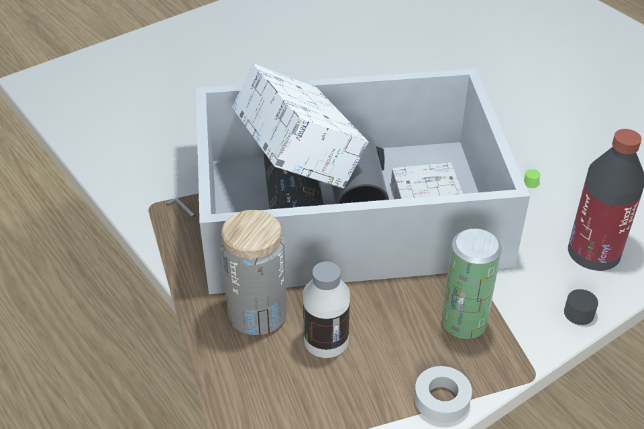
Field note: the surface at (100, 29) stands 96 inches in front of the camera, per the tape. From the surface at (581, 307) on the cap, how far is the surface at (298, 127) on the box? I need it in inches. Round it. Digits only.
13
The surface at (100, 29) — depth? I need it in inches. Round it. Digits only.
96
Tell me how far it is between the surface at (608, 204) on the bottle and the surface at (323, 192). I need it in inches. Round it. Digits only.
12
